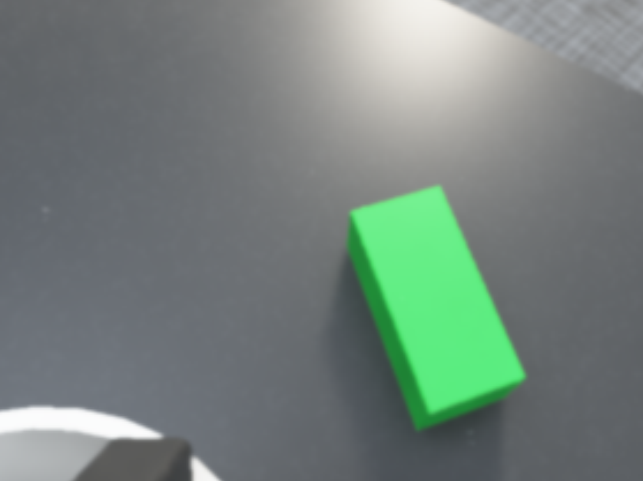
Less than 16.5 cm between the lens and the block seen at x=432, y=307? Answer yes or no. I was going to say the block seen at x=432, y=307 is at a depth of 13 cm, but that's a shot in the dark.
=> No
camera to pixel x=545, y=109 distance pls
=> Approx. 28.5 cm
